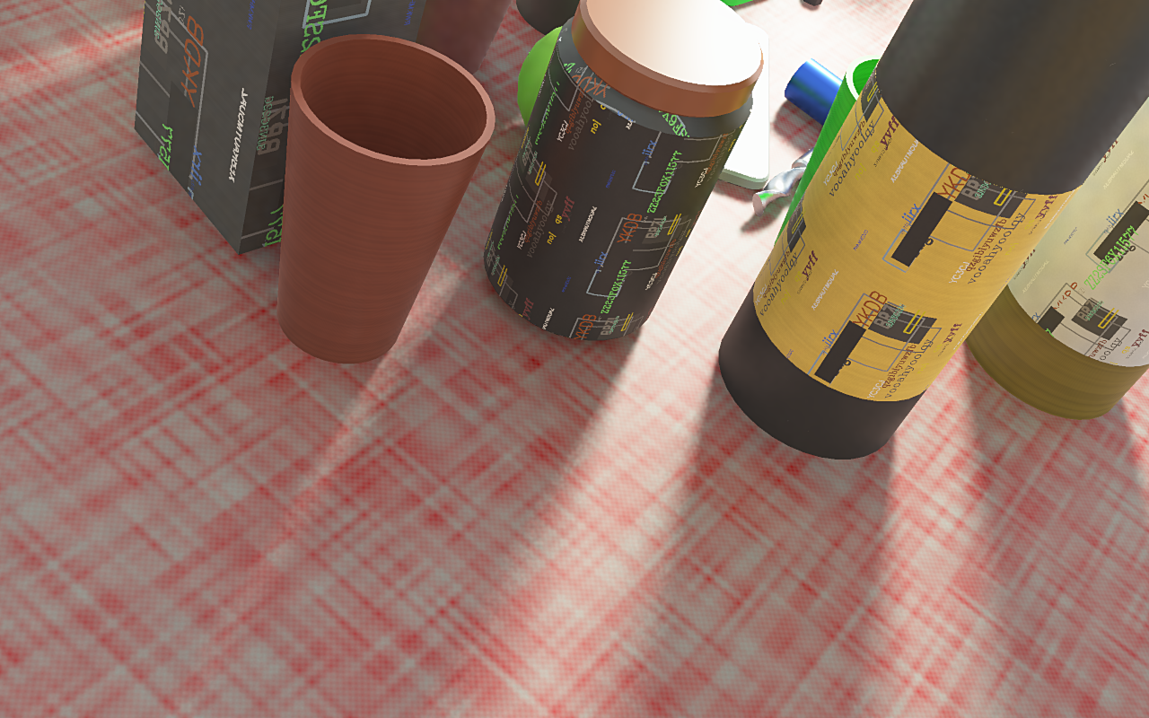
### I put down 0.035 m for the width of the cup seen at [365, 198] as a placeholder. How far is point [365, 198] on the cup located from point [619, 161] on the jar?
~0.102 m

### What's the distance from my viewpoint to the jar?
Depth: 0.49 m.

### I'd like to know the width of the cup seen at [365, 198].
Maybe 0.063 m.

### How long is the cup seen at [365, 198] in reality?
I'd put the cup seen at [365, 198] at 0.125 m.

